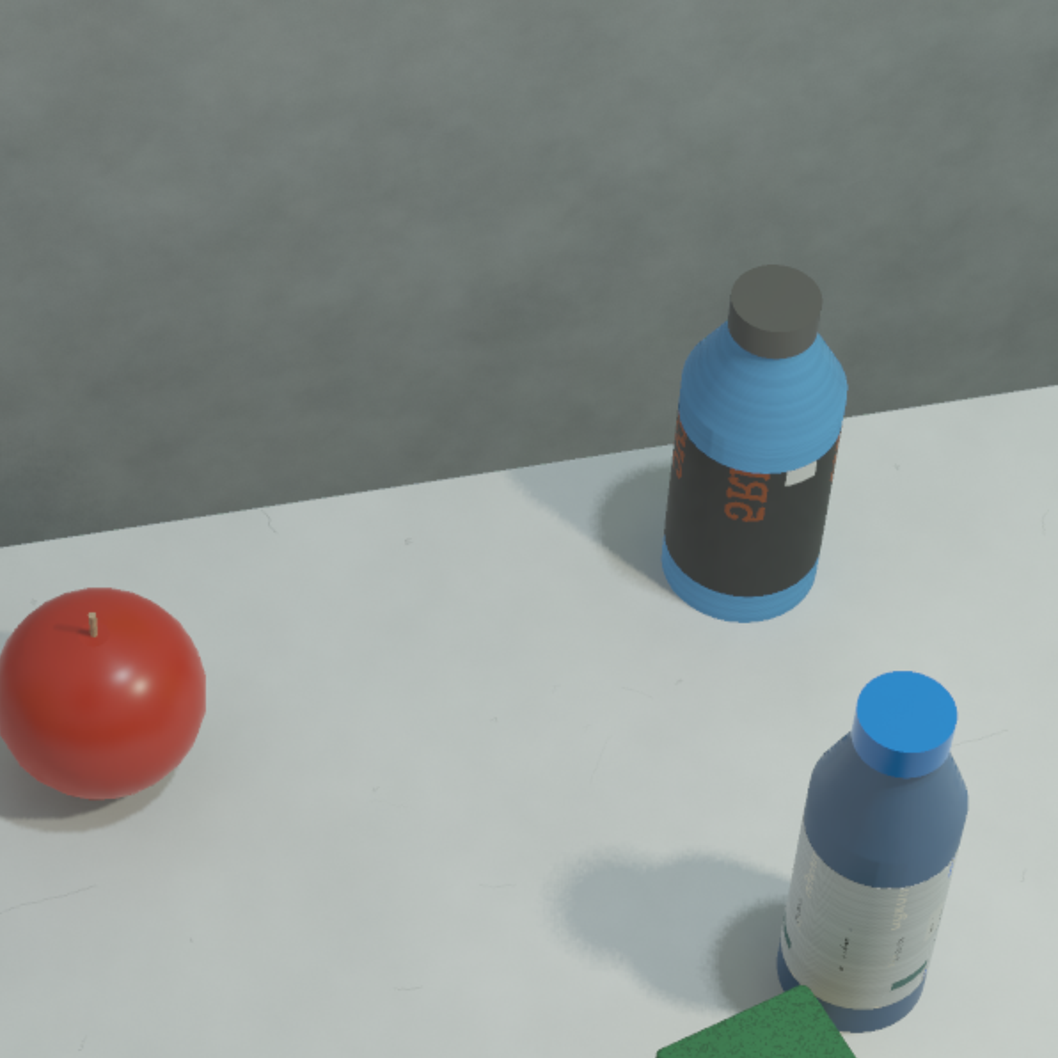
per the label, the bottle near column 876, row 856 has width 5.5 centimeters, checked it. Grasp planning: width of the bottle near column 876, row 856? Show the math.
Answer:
Actual size ≈ 5.5 cm, as given
There's nothing to calculate: the width is 5.5 cm.
